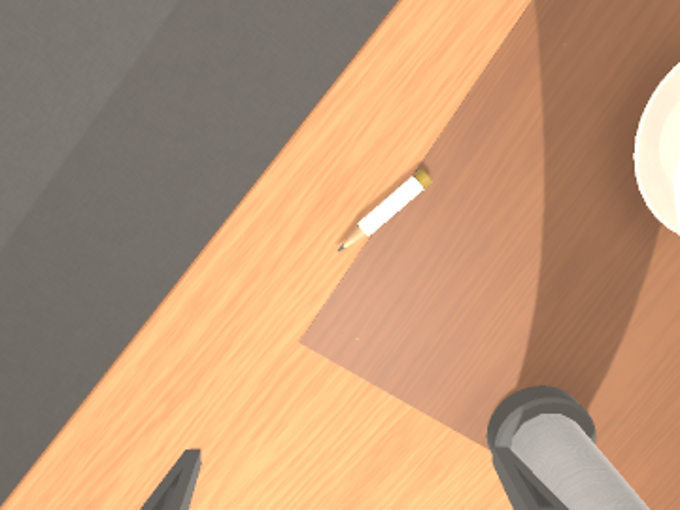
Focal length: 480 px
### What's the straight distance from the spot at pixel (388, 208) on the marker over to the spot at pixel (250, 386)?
approx. 0.194 meters

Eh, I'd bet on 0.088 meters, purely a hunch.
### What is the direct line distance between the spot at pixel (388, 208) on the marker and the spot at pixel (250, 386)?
approx. 0.194 meters

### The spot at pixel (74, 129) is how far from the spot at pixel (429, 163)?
approx. 0.964 meters

